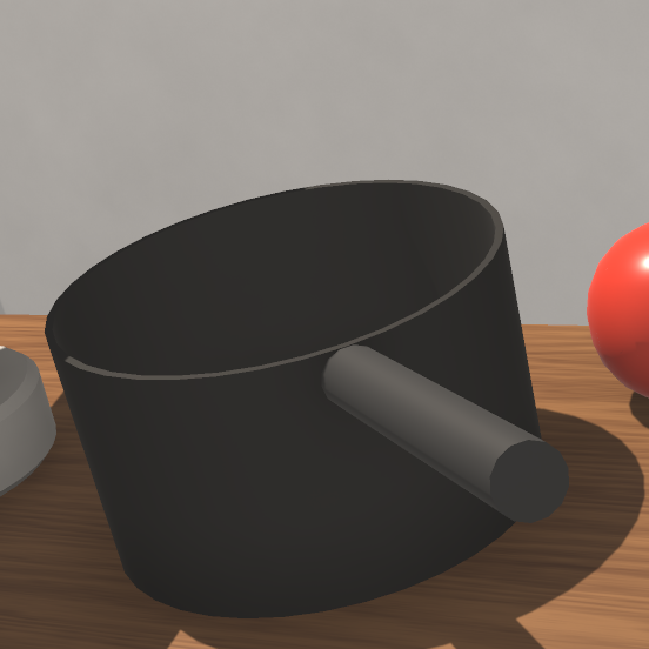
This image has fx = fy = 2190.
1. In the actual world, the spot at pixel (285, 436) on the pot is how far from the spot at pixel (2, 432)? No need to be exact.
0.2m
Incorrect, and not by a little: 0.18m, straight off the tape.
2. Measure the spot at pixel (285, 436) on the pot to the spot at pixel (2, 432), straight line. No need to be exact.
0.18m
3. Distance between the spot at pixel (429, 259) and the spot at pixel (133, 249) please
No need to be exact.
0.1m
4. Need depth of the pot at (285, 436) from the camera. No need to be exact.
0.65m
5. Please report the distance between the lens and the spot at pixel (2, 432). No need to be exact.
0.79m
